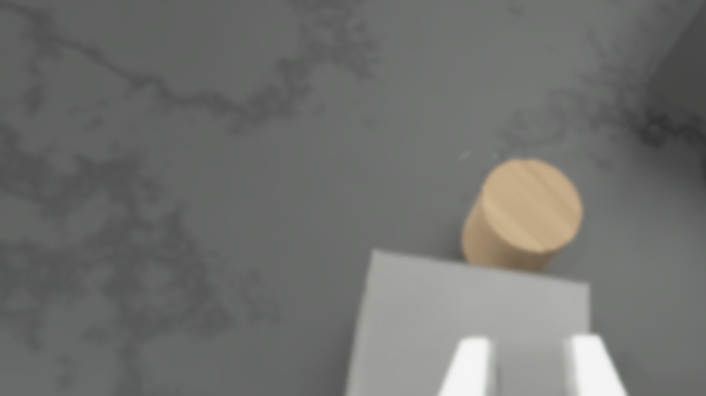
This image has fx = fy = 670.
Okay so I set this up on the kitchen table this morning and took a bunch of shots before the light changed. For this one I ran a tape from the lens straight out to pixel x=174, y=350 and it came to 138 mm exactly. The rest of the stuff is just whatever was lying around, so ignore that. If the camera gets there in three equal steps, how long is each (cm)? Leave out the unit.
4.6
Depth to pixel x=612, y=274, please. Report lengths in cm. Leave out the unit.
15
